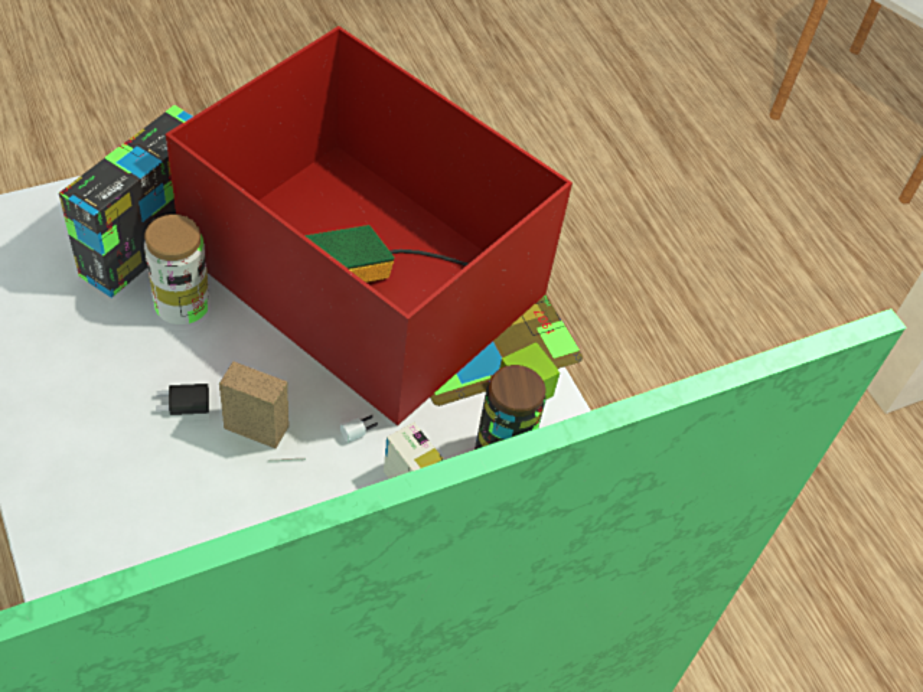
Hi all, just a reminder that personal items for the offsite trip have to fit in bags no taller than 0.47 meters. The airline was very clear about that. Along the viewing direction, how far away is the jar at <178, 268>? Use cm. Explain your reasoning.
True span ~ 7.0 cm
Edges: (148, 274), (205, 265)
Apparent span = sqrt((205 - 148)**2 + (274 - 265)**2) = 58 px
Focal length ~ 1220 px
Distance from the camera = focal length * true span / apparent span = 1220 * 7.0 / 58 = 147.2 cm
